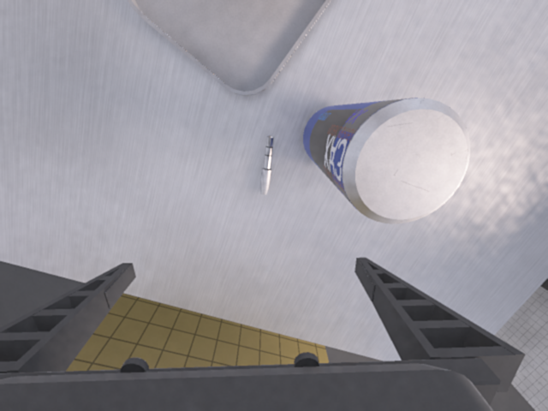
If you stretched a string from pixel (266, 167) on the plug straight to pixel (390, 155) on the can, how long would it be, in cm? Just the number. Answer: 13.9
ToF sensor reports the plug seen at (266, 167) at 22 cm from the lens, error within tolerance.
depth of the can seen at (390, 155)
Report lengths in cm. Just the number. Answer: 9.4
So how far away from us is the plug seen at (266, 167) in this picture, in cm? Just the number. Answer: 22
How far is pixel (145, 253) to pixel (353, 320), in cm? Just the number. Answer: 25.4
